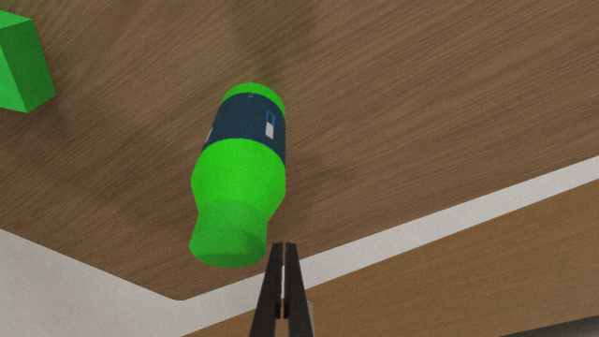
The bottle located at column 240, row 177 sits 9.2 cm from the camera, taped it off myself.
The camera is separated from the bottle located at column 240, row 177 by 9.2 cm.
